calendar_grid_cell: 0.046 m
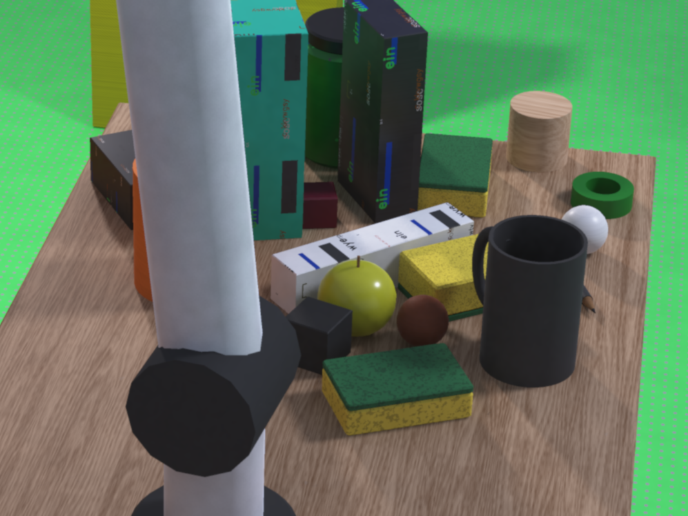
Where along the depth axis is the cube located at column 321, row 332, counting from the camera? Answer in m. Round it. 1.8 m
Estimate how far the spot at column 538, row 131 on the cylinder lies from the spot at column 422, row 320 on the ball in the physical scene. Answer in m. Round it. 0.3 m
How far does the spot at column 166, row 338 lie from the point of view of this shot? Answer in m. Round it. 1.5 m
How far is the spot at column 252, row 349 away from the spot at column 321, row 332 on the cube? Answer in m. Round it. 0.3 m
